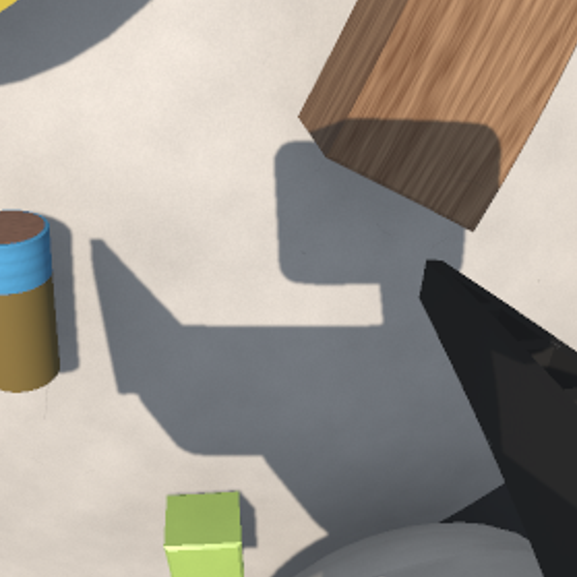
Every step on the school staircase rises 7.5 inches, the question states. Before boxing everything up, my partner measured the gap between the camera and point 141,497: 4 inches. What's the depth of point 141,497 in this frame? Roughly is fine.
4 inches

